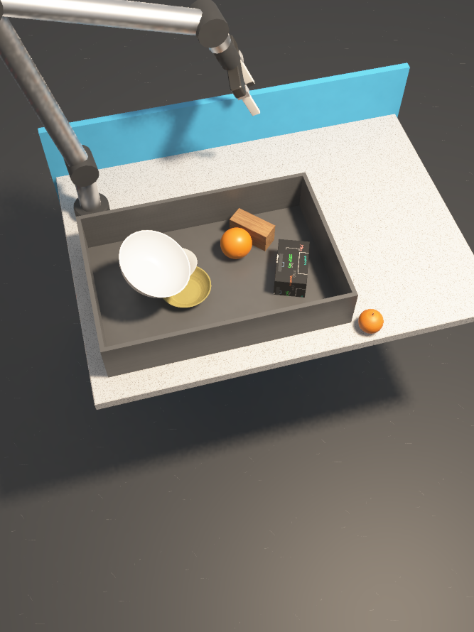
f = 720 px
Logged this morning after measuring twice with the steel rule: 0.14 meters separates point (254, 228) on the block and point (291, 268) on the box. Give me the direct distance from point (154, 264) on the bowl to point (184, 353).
It comes to 0.21 meters.

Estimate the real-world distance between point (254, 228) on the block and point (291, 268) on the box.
It's 0.14 meters, as stated.

